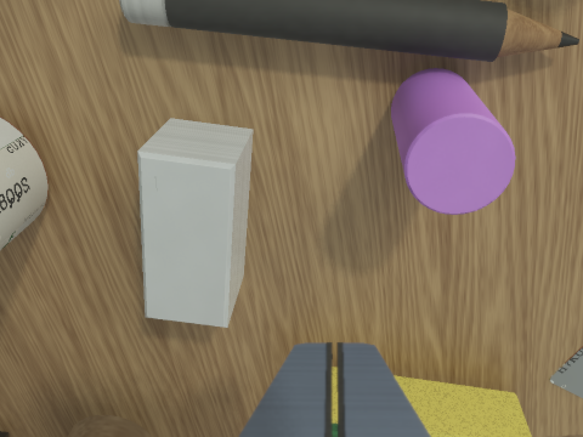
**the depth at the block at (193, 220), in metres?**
Somewhere near 0.18 m.

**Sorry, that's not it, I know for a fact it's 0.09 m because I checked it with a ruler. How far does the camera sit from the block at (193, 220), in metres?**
It's 0.09 m.

